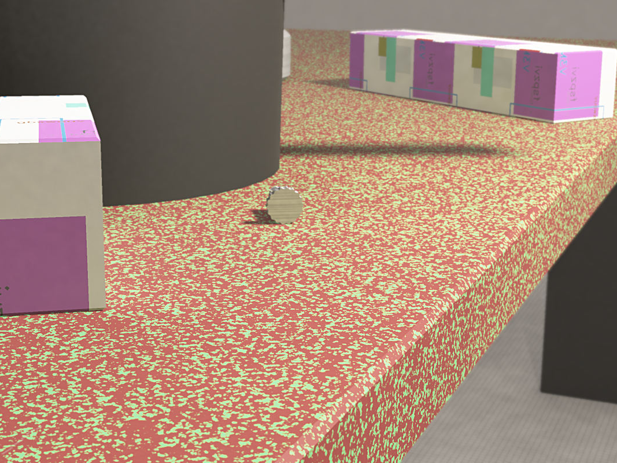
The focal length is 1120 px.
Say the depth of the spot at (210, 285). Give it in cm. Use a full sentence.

Measured from the camera, the spot at (210, 285) is 29.4cm away.

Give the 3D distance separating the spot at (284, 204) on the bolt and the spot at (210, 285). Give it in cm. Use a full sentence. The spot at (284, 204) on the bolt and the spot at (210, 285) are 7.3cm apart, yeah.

The Euclidean distance from the spot at (284, 204) on the bolt to the spot at (210, 285) measures 7.3cm.

